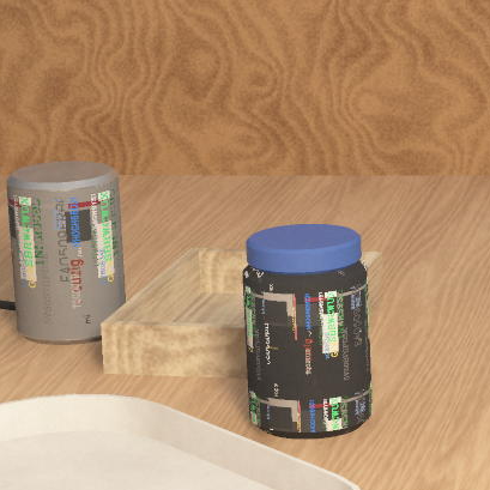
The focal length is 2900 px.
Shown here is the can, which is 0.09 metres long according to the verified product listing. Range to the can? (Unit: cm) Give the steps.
Actual size = 9.0 cm, as given
Edges: (61, 162), (73, 344)
Size in the image = sqrt((73 - 61)^2 + (344 - 162)^2) = 182 px
Distance = focal length * actual size / size in the image = 2900 * 9.0 / 182 = 143.4 cm
